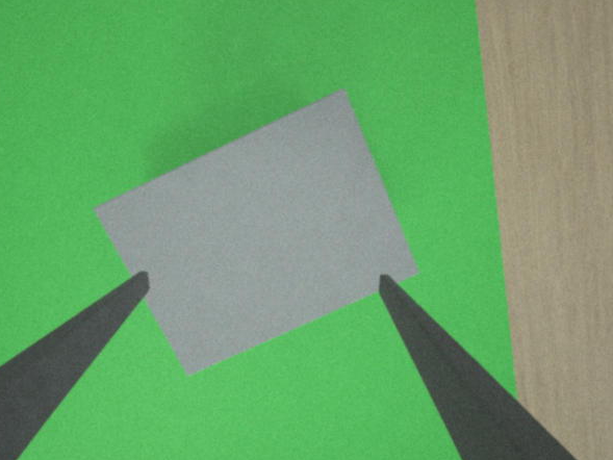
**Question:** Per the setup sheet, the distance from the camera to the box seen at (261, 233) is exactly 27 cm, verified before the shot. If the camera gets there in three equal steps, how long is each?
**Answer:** 9 cm

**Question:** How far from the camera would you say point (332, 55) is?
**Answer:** roughly 36.6 cm

